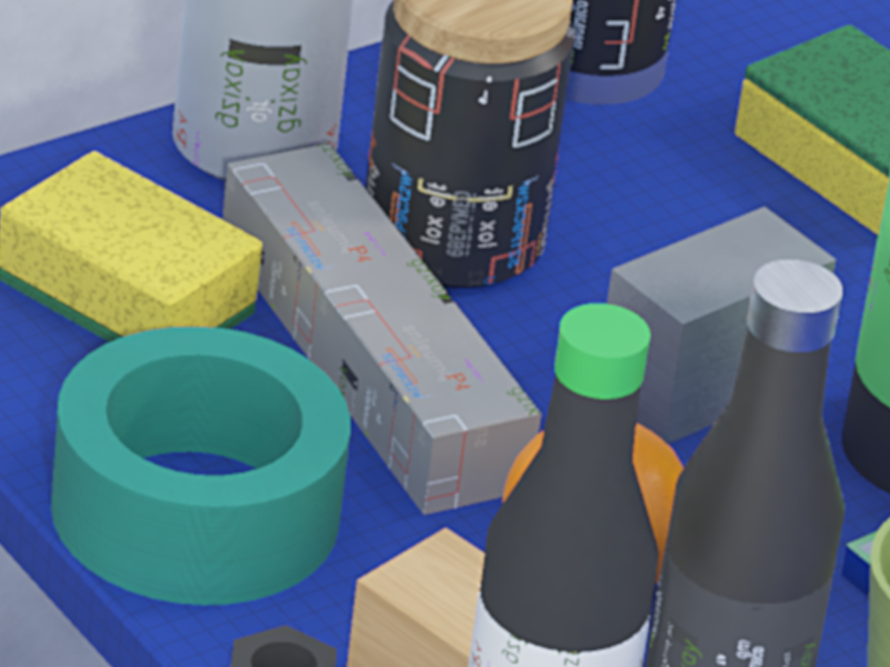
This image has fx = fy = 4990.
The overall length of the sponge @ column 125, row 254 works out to 0.1 m.
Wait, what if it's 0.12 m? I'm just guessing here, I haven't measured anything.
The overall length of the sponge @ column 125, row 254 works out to 0.1 m.
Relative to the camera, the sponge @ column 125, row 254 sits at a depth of 2.02 m.
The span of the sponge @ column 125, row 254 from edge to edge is 0.07 m.
